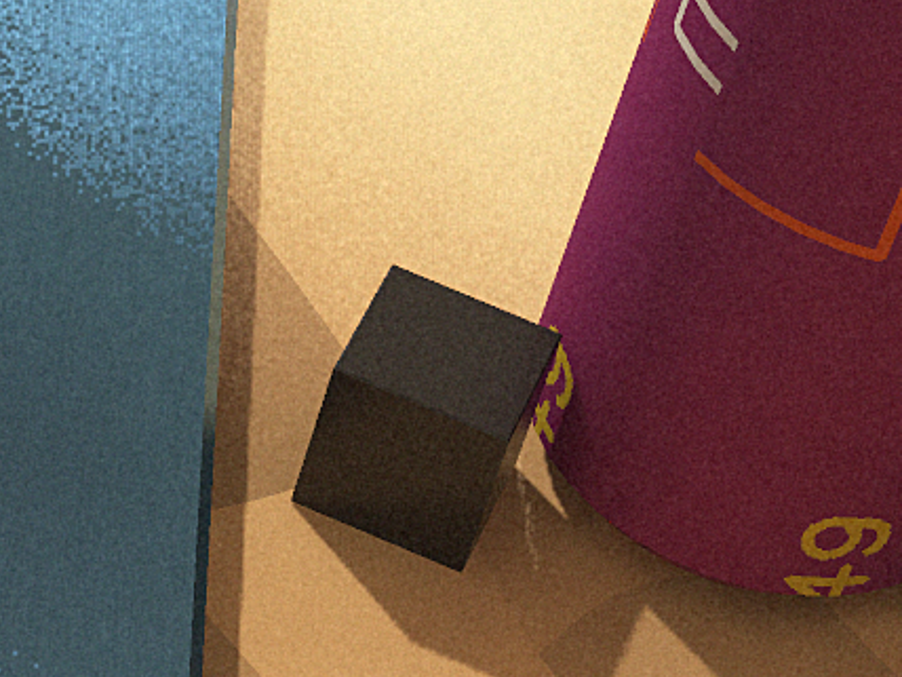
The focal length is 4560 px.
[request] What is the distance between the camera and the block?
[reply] ~0.586 meters.
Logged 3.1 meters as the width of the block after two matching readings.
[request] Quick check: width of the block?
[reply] 3.1 meters can't be right. It looks like about 0.026 meters.
